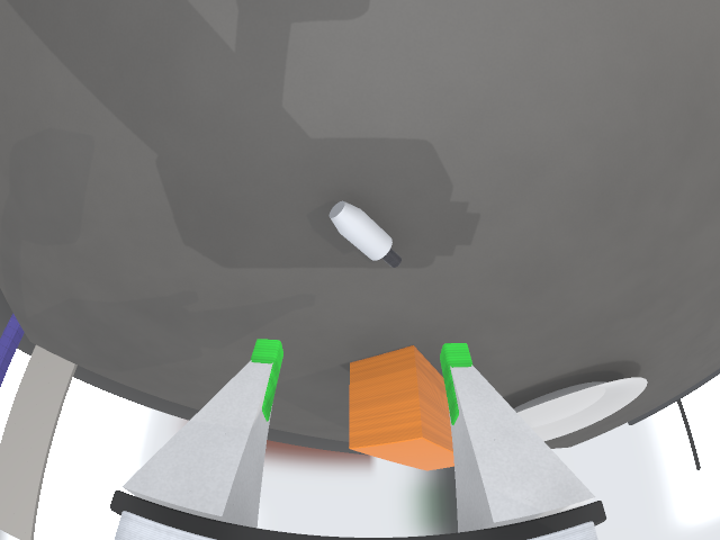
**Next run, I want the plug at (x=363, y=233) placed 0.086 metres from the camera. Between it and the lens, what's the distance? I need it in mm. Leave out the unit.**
115

